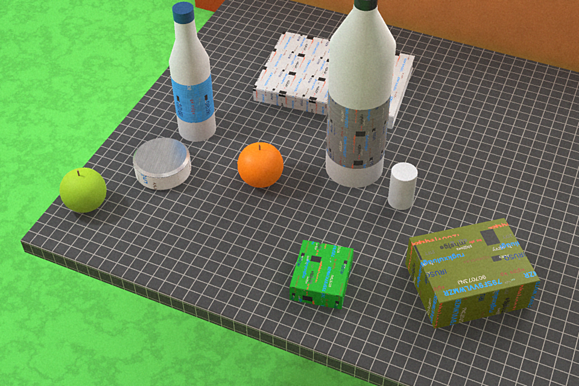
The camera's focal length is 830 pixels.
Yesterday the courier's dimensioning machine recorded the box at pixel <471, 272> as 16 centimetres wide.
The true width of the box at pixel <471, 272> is 16 centimetres.
